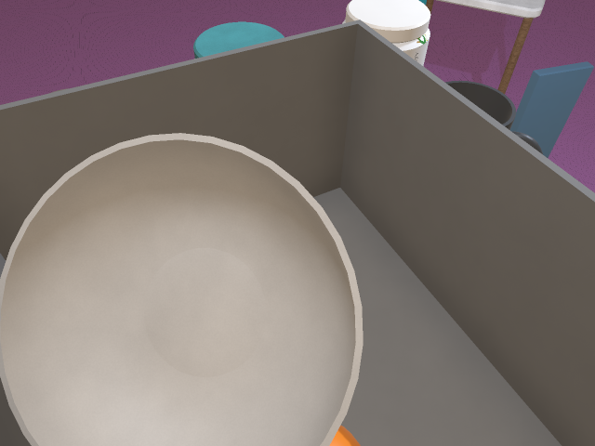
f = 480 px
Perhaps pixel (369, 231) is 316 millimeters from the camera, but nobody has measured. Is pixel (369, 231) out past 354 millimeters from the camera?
yes

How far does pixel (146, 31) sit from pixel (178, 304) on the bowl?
2369 millimeters

